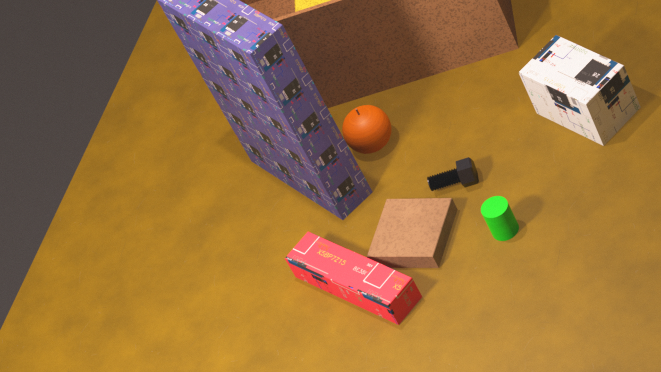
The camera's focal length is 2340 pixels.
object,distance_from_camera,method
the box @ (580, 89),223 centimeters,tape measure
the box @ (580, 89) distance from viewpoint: 223 centimeters
